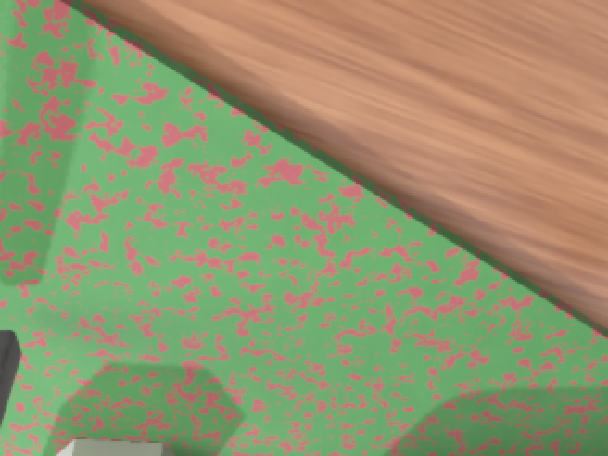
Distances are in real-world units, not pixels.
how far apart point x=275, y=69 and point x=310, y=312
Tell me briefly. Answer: Point x=275, y=69 and point x=310, y=312 are 50 millimetres apart.
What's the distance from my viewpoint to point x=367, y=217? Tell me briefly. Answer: The depth of point x=367, y=217 is 125 millimetres.
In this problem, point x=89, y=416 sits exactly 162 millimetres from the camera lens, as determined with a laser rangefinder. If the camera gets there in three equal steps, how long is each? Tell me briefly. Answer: It works out to 54 millimetres.
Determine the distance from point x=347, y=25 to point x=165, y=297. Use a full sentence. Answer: Measured in 3D, the distance from point x=347, y=25 to point x=165, y=297 is 59 millimetres.
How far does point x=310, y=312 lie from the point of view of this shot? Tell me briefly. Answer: The camera depth at point x=310, y=312 is 141 millimetres.
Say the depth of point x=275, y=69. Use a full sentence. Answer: Relative to the camera, point x=275, y=69 sits at a depth of 107 millimetres.
